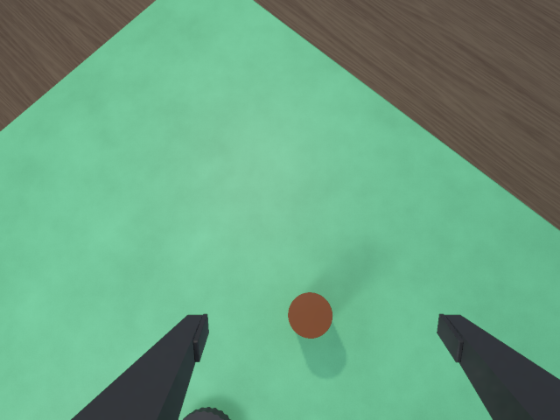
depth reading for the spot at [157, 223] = 0.38 meters
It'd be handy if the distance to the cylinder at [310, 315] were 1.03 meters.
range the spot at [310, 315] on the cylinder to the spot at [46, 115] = 0.36 meters
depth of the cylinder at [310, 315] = 0.29 meters
